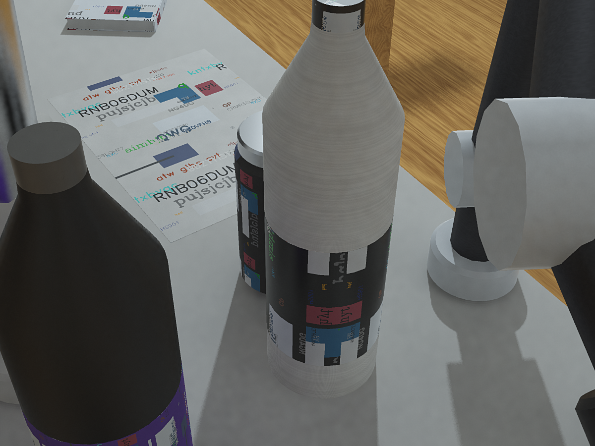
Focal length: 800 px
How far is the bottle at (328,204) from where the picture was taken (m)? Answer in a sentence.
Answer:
The depth of the bottle at (328,204) is 0.484 meters.
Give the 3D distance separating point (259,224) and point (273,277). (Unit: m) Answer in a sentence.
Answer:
As the crow flies, point (259,224) to point (273,277) is 0.091 meters.
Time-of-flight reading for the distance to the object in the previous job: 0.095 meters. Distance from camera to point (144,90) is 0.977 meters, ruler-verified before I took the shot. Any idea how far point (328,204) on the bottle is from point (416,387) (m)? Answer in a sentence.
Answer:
From point (328,204) on the bottle to point (416,387) it is 0.218 meters.
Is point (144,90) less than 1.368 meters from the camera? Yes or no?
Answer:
yes
